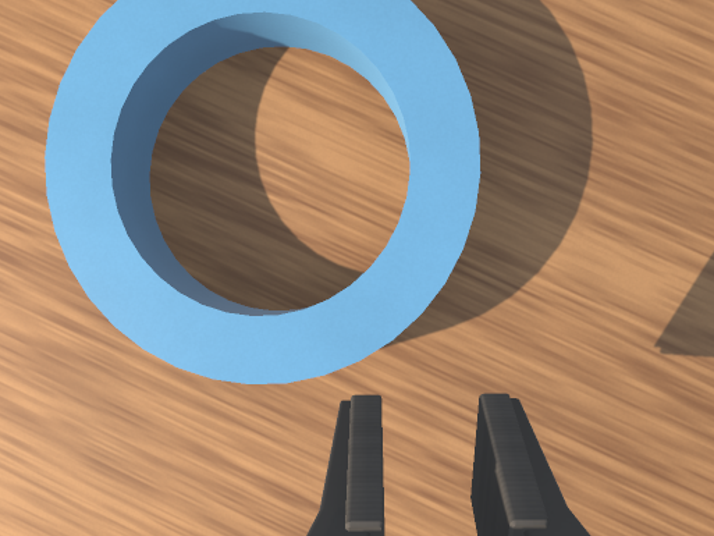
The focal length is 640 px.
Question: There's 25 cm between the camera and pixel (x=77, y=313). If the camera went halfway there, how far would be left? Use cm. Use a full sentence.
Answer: Going by the figure you gave, it's 12.5 cm.

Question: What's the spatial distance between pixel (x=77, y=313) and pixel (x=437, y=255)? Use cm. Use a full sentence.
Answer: The distance from pixel (x=77, y=313) to pixel (x=437, y=255) is 14.2 cm.

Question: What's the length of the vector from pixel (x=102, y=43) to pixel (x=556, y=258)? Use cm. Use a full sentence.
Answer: Measured in 3D, the distance from pixel (x=102, y=43) to pixel (x=556, y=258) is 17.4 cm.

